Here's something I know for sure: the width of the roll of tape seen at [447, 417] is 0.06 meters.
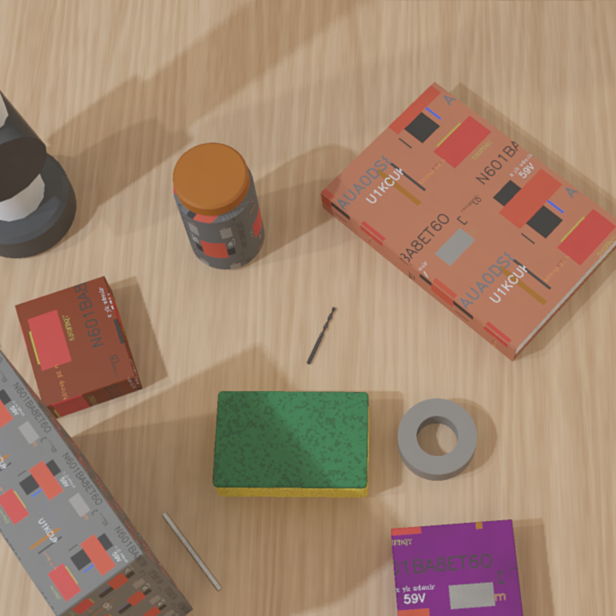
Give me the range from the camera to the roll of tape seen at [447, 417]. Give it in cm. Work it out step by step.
Actual size = 6.0 cm (from the question)
Opposite edges: (398, 439), (476, 439)
Size in the image = 476 − 398 = 78 px
Focal length ≈ 1290 px
Depth = focal length × actual size ÷ size in the image = 1290 × 6.0 ÷ 78 = 99.2 cm
